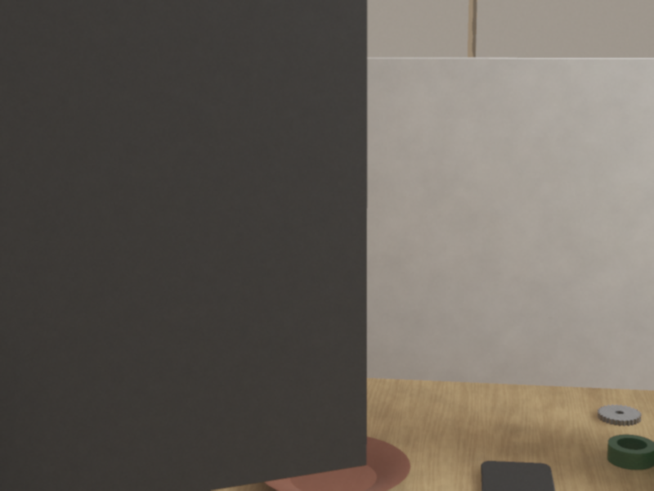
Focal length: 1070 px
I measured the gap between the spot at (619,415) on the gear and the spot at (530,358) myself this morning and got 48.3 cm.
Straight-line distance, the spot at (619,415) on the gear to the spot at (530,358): 48.3 cm.
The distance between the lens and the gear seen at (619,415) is 149.9 cm.
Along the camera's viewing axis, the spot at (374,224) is 196.3 cm out.
